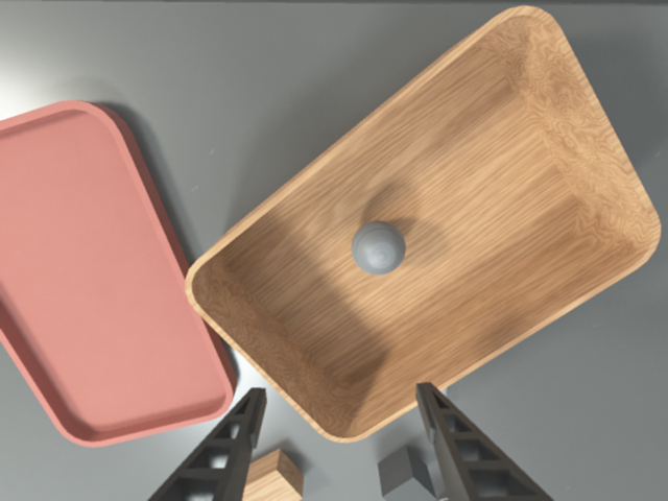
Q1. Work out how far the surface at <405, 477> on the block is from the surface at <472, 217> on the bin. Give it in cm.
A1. 23.6 cm.

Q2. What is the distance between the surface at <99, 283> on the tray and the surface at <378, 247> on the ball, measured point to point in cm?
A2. 22.7 cm.

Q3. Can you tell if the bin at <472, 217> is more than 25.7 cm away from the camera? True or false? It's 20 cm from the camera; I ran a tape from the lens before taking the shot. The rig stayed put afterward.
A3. False.

